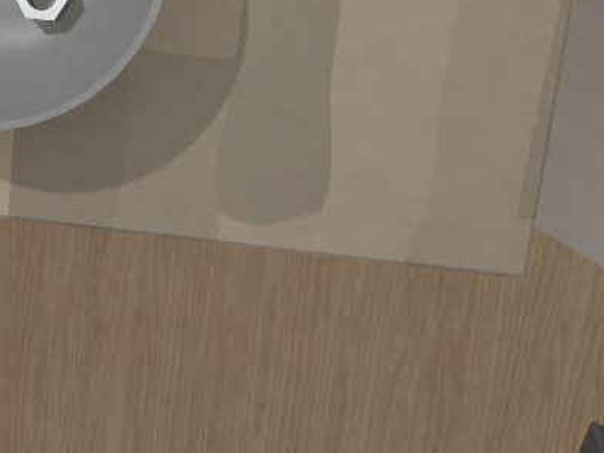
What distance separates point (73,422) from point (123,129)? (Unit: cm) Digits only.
73
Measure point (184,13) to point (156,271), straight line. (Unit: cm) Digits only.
65.7
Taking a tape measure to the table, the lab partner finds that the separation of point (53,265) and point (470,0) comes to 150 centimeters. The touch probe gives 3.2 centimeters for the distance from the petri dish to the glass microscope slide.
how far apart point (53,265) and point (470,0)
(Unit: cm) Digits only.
150
